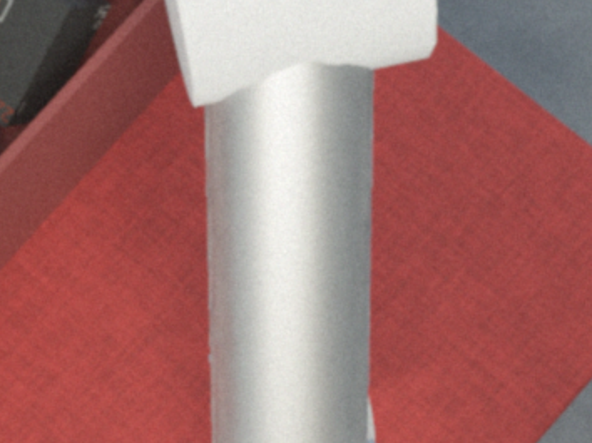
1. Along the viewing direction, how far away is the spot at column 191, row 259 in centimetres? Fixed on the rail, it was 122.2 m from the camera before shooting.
122.2 m can't be right. It looks like about 122.2 cm.
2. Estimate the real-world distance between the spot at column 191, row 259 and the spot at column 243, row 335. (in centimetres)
62 cm
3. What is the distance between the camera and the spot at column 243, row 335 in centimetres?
60.5 cm
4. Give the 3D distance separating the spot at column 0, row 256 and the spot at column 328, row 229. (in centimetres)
64.8 cm
